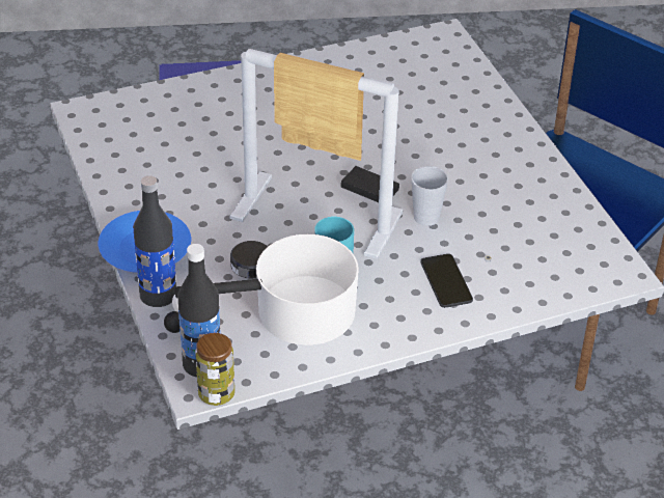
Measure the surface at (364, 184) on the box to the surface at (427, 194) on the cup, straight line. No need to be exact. 0.2 metres.
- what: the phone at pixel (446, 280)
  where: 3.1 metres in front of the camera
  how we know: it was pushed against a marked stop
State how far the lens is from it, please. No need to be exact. 3.1 metres.
